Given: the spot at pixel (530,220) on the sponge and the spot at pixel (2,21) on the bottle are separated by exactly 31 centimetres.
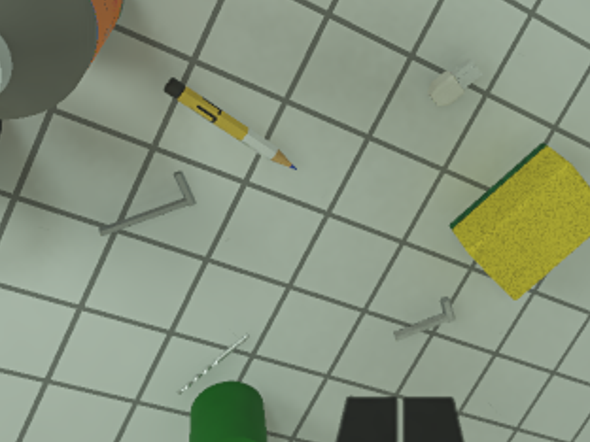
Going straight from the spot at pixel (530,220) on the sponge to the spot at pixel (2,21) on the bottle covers 31 centimetres.
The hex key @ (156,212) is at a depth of 43 centimetres.
